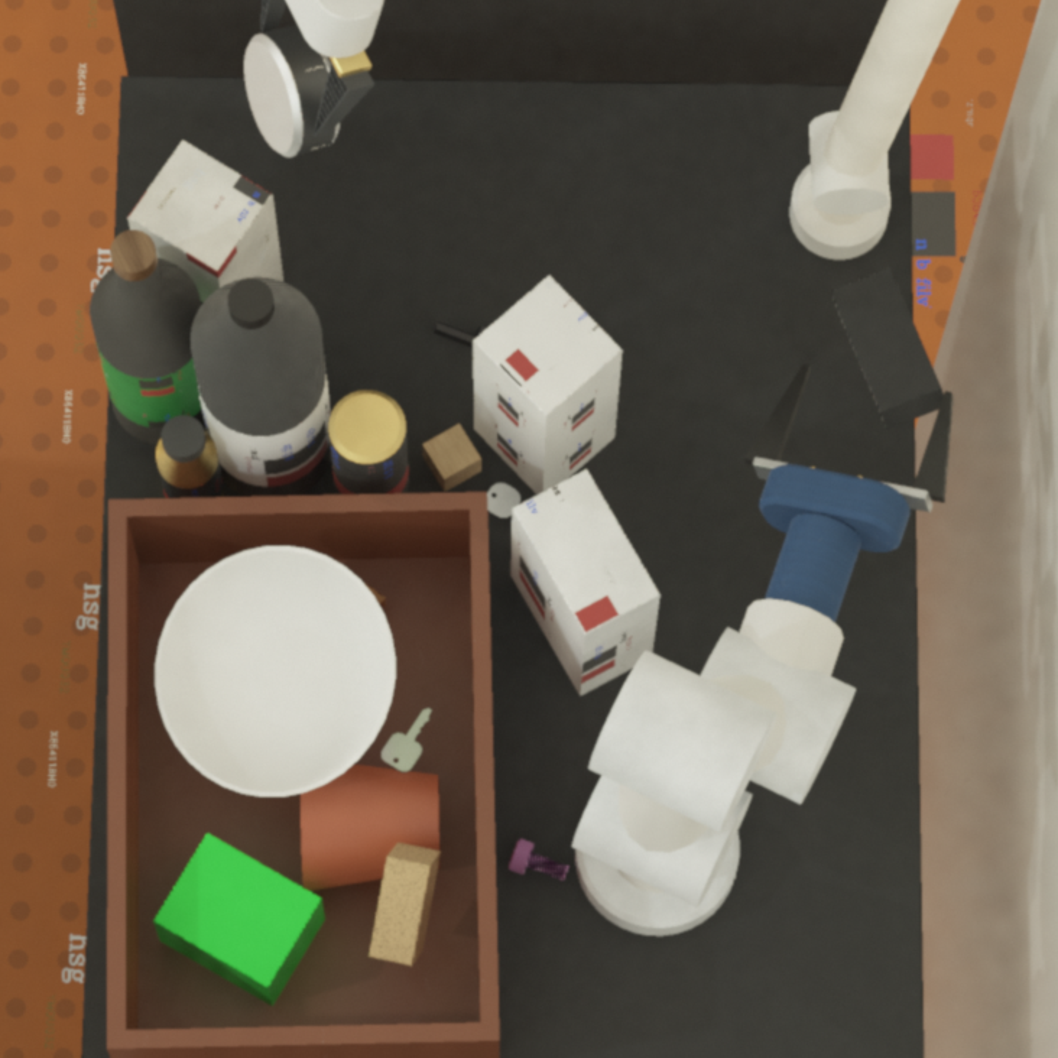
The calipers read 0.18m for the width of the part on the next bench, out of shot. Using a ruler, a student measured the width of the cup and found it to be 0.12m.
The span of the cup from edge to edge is 0.12m.
